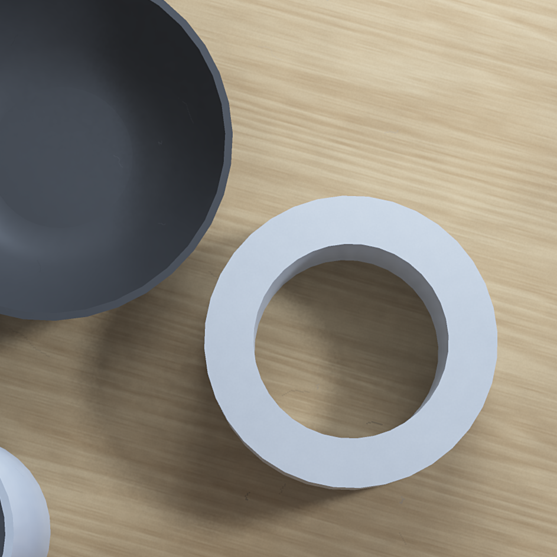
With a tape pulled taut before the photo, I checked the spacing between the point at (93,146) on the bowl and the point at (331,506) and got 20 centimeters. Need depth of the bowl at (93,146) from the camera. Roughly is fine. Seen from the camera, the bowl at (93,146) lies at a depth of 91 centimeters.
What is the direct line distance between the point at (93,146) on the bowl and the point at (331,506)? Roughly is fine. Measured point to point, the point at (93,146) on the bowl and the point at (331,506) are 20 centimeters apart.
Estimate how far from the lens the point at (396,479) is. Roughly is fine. Relative to the camera, the point at (396,479) sits at a depth of 84 centimeters.
